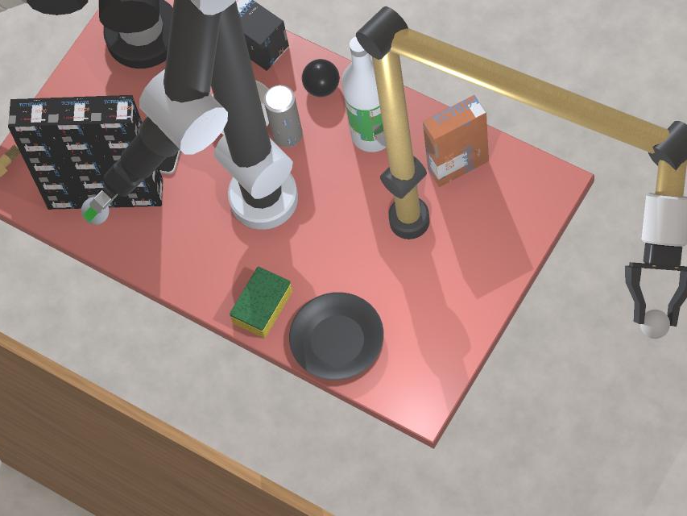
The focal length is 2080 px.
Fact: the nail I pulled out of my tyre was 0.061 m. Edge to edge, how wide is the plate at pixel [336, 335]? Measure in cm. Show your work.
Depth ≈ 344.2 cm
Opposite edges: (289, 335), (383, 335)
Size in pixels = 383 - 289 = 94 px
Actual size = depth * size in pixels / focal length = 344.2 * 94 / 2080 = 15.6 cm
